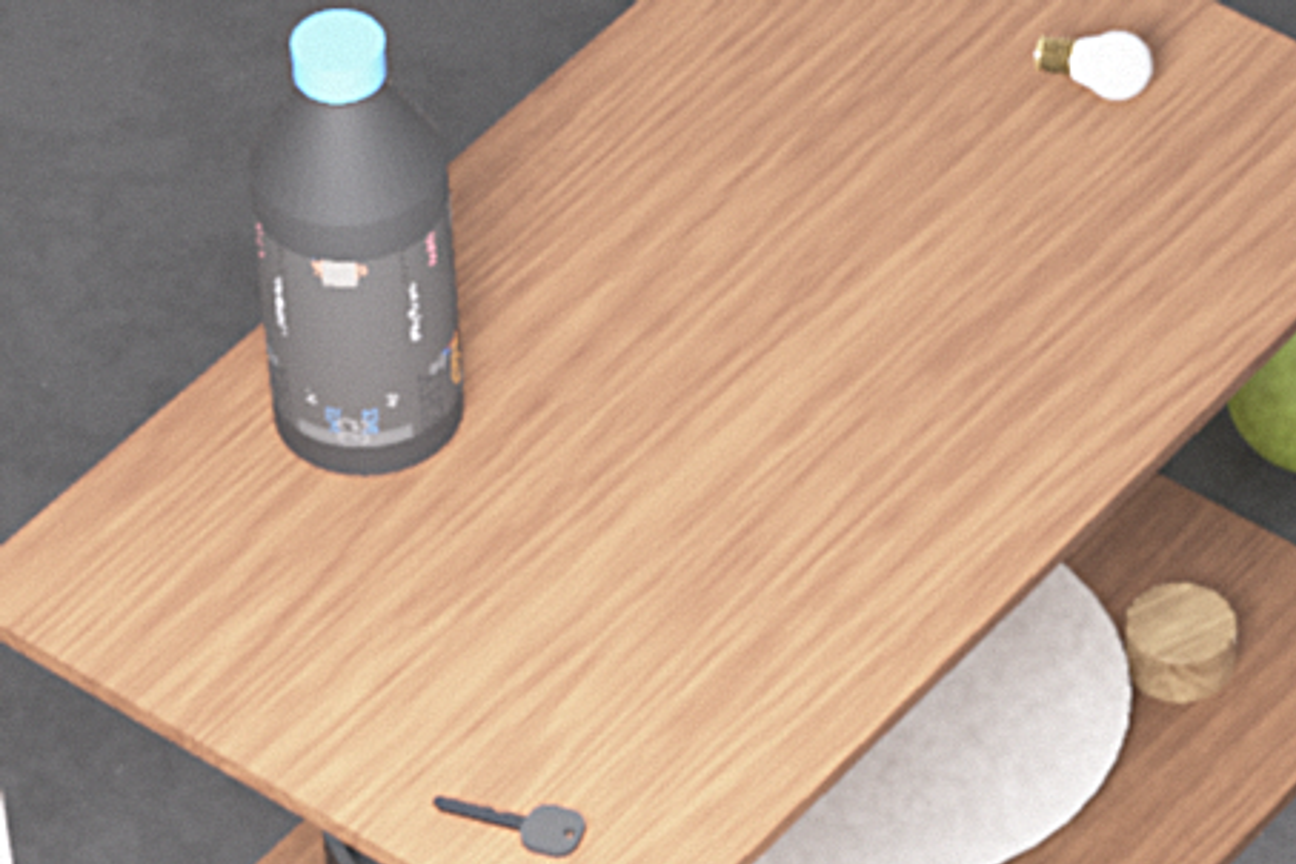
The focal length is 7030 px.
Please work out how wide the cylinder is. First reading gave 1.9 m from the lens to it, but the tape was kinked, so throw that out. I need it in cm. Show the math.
Distance ≈ 269.7 cm
Edges: (1125, 642), (1234, 642)
Size in pixels = 1234 - 1125 = 109 px
True size = distance · size in pixels / focal length = 269.7 · 109 / 7030 = 4.2 cm
